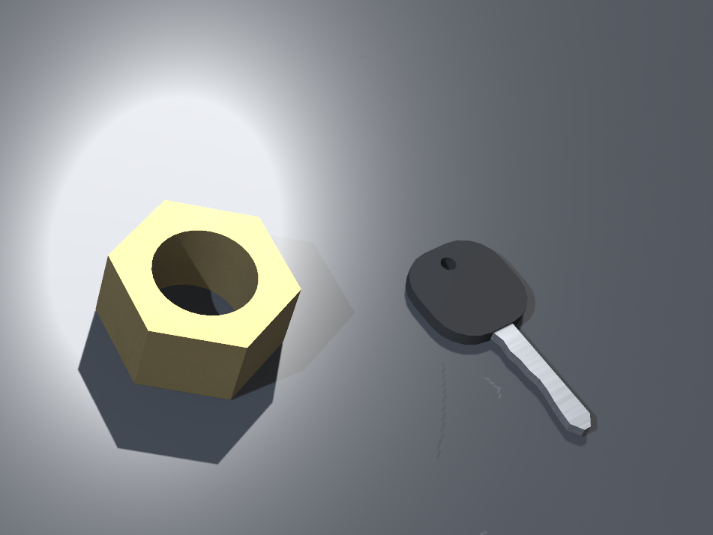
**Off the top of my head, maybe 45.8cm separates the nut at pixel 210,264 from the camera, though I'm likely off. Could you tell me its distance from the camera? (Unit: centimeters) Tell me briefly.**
52.9 centimetres, roughly.

